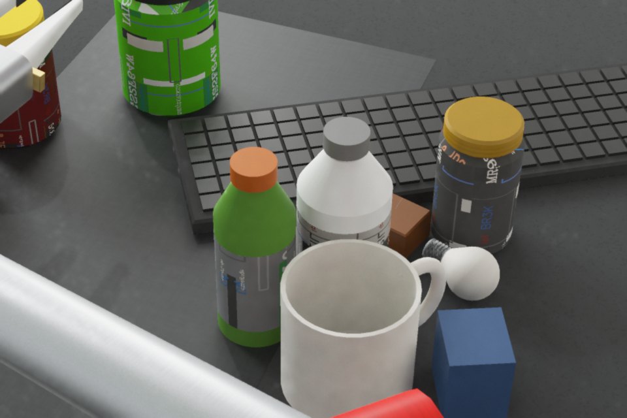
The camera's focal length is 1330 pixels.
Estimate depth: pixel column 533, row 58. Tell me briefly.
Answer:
Roughly 117.6 cm.
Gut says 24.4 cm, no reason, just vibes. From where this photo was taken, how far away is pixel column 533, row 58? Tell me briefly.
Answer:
Its depth is about 117.6 cm.
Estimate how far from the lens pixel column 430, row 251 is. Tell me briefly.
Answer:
94.8 cm, roughly.
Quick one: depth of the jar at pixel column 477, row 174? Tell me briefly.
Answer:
92.1 cm.
